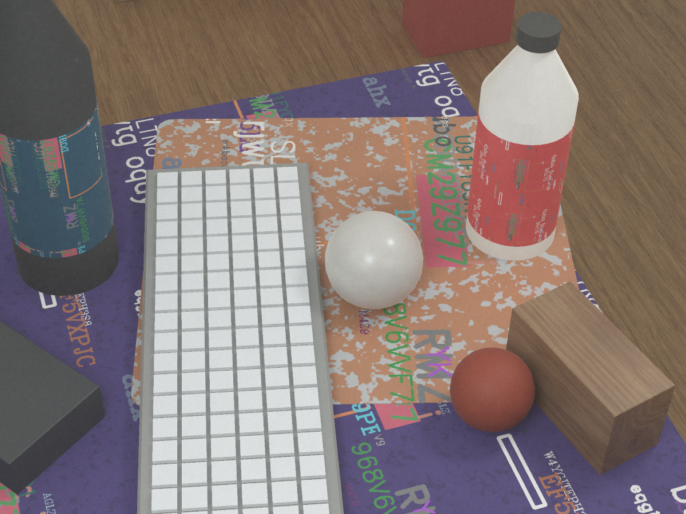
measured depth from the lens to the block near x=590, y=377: 866mm
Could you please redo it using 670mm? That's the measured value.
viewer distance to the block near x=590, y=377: 670mm
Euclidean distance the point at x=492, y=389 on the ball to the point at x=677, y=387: 1026mm
